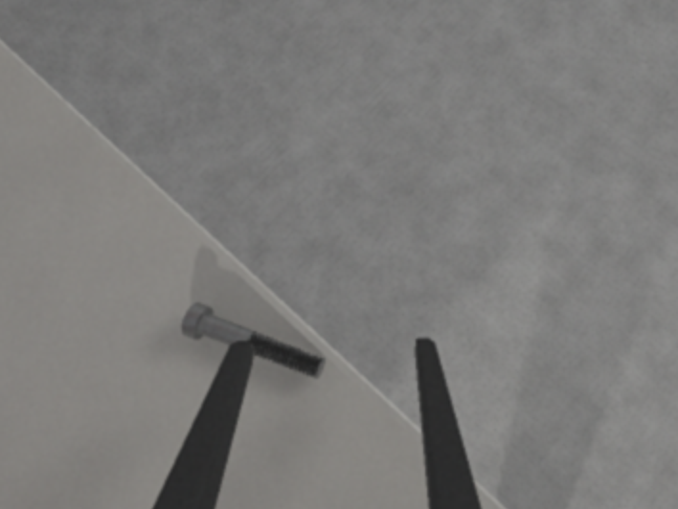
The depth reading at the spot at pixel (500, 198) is 104 centimetres.
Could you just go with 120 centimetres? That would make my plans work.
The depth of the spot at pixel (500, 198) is 104 centimetres.
